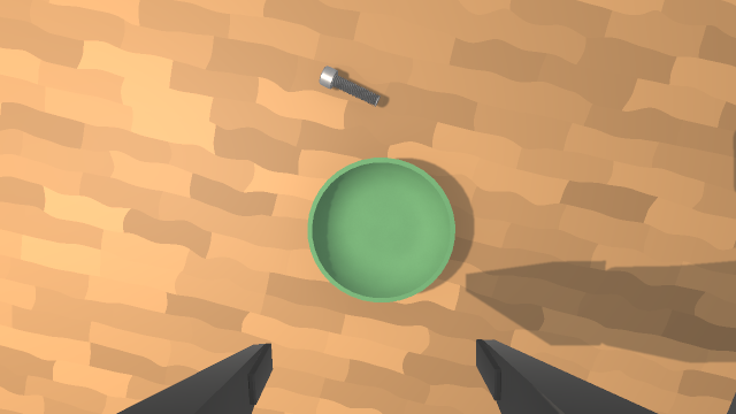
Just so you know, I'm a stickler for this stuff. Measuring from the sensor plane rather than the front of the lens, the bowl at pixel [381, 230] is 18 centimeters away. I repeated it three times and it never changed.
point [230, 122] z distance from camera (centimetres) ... 17.9
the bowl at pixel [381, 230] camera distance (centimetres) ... 18
